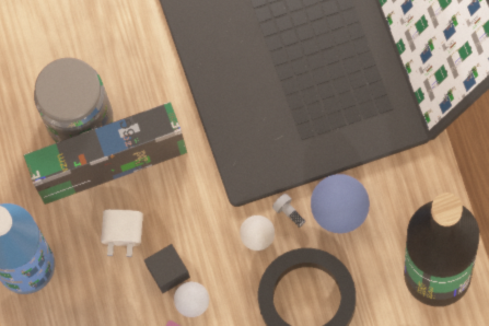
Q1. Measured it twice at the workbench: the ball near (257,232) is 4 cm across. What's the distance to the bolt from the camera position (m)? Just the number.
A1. 2.63

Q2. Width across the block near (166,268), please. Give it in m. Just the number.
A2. 0.04

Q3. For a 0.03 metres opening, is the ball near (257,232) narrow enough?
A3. No

